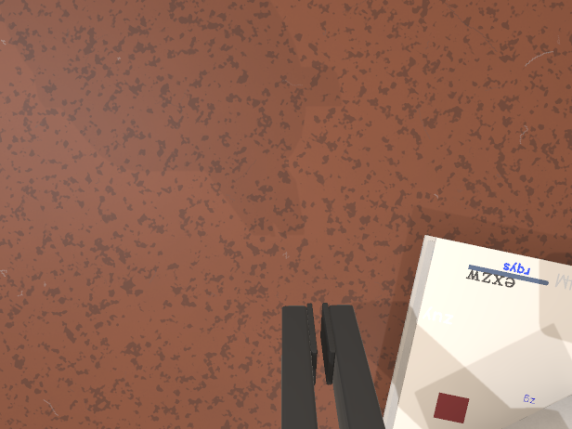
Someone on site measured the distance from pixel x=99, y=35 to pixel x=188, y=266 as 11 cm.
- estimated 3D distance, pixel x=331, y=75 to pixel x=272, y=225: 7 cm
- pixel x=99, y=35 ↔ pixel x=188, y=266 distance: 11 cm
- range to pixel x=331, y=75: 13 cm
